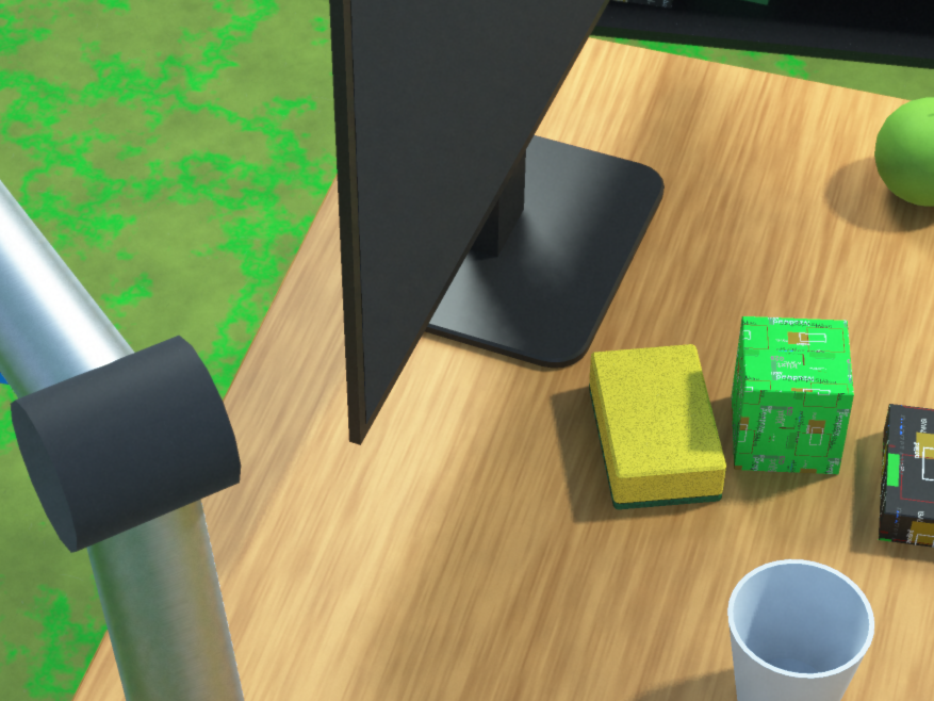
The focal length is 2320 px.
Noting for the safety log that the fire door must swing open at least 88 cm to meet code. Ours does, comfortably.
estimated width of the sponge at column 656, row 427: 8 cm
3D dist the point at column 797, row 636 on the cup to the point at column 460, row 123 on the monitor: 39 cm
